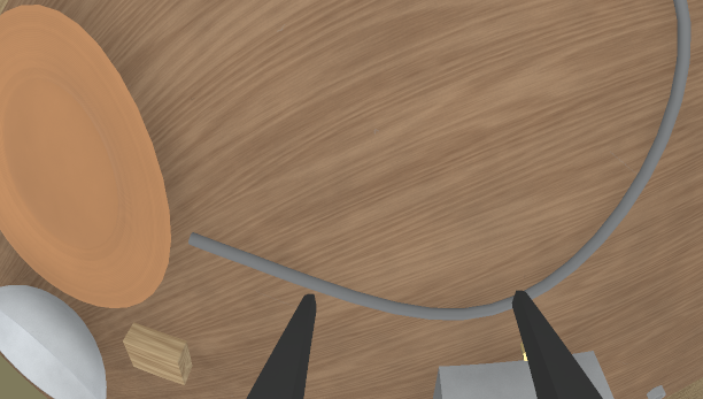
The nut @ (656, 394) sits 22.4 cm from the camera.
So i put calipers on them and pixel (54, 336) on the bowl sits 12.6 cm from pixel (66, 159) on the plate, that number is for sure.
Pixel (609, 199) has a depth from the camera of 14.1 cm.
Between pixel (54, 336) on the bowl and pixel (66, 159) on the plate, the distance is 12.6 cm.
